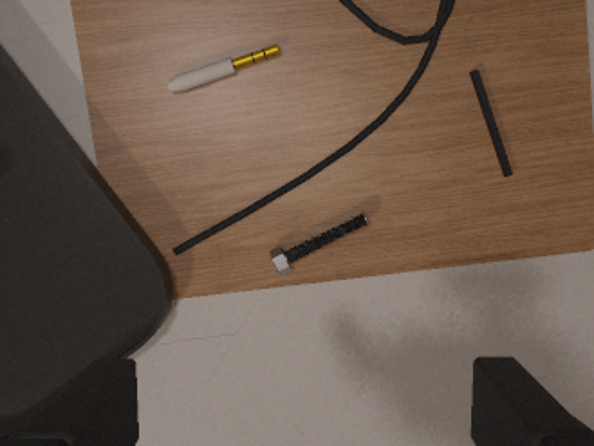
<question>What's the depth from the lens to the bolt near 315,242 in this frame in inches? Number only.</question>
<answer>16.4</answer>
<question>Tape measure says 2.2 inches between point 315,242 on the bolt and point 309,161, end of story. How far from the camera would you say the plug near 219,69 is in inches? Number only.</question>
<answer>17.4</answer>
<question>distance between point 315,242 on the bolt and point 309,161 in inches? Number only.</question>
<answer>2.2</answer>
